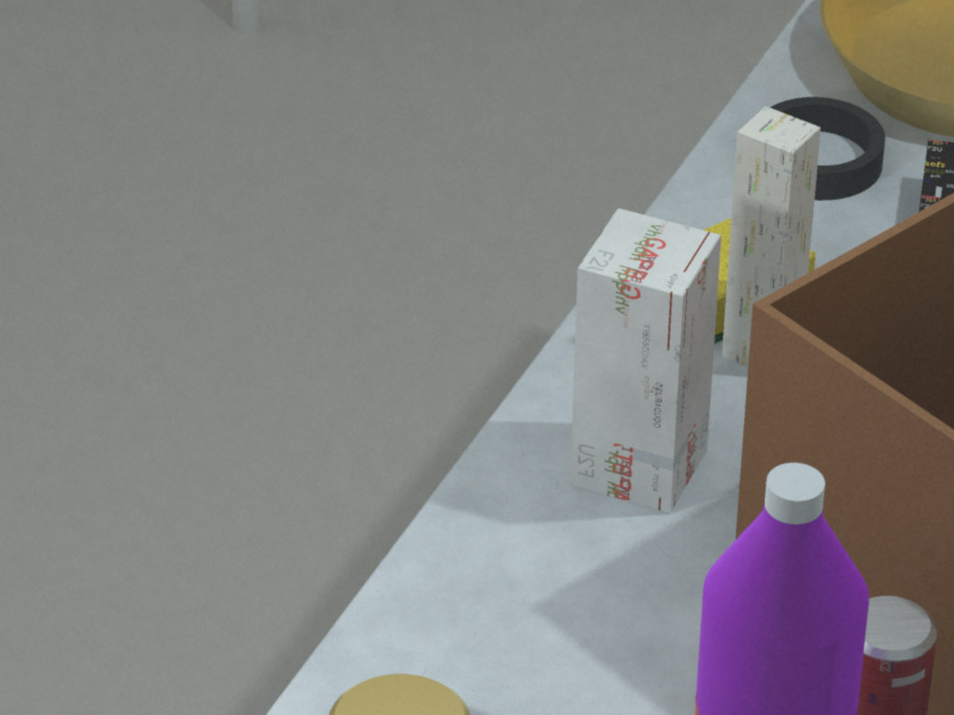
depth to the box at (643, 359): 2.2 m
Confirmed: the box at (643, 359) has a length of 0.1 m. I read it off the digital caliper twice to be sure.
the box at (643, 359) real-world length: 0.1 m
